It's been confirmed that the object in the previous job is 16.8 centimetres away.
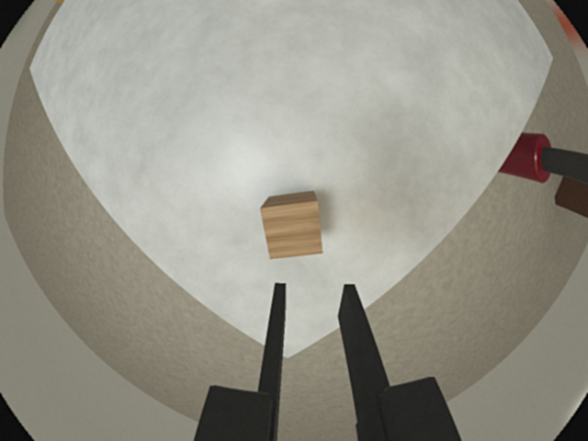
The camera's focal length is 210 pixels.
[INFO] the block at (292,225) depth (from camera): 18.7 centimetres.
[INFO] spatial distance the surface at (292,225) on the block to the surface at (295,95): 13.6 centimetres.
